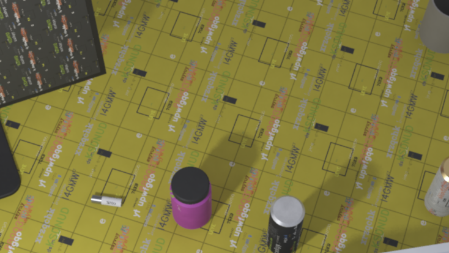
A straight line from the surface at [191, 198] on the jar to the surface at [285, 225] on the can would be 0.15 m long.
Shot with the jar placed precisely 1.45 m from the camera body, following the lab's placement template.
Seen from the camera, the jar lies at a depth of 1.45 m.
